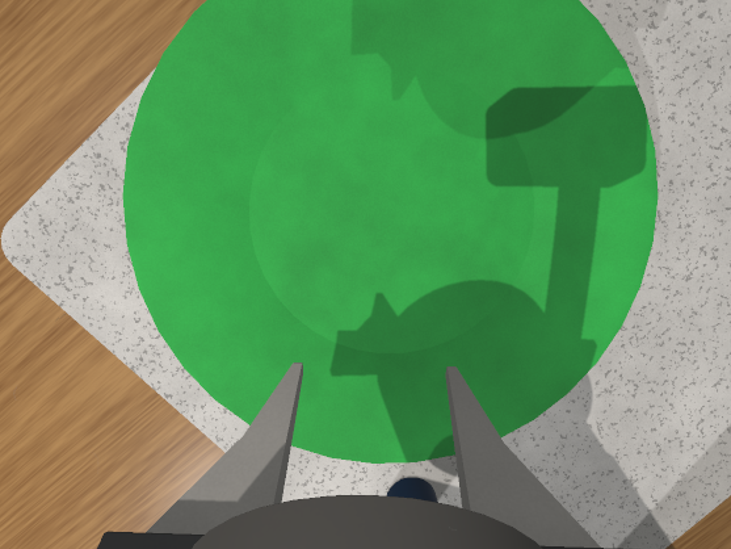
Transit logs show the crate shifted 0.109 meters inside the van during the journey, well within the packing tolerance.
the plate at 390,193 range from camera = 0.235 meters
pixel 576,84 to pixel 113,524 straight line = 0.338 meters
